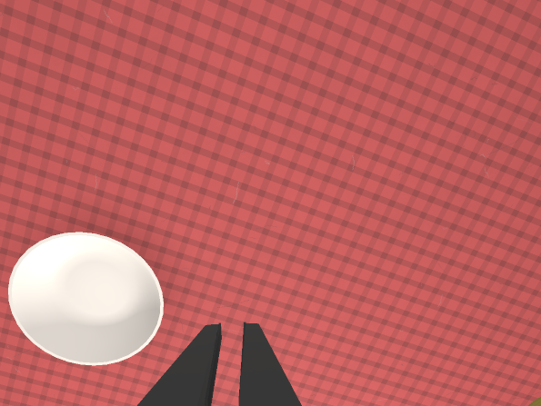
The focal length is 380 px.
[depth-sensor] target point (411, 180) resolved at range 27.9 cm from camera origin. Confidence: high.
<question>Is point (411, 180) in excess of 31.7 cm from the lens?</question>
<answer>no</answer>
